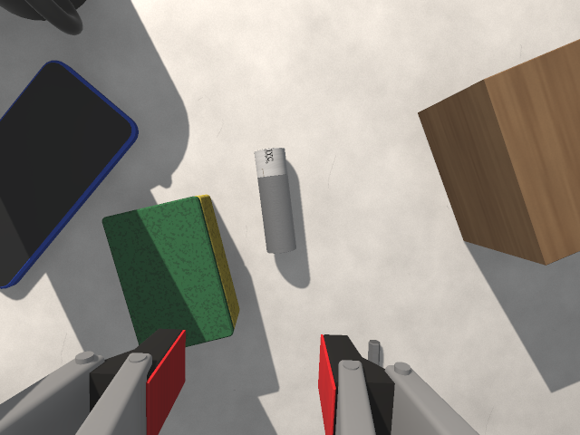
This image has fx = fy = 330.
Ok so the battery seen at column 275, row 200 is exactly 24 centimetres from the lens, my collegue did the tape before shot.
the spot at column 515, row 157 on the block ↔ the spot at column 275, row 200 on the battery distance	15 centimetres.
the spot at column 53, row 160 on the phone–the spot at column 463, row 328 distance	35 centimetres.
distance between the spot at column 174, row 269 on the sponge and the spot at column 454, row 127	21 centimetres.
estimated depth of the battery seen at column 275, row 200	24 centimetres.
